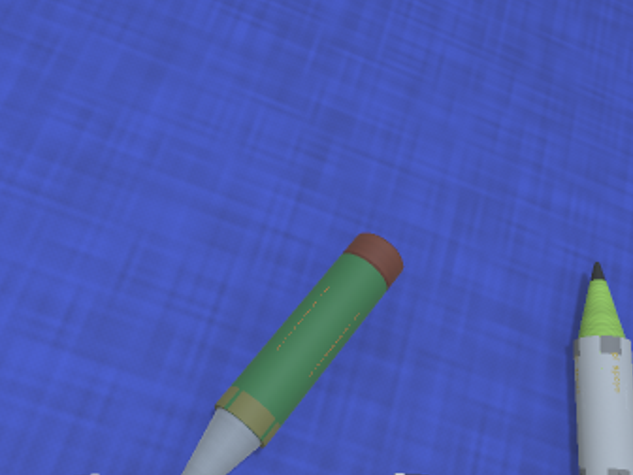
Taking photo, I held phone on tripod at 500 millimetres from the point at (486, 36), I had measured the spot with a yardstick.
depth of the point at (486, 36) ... 500 millimetres
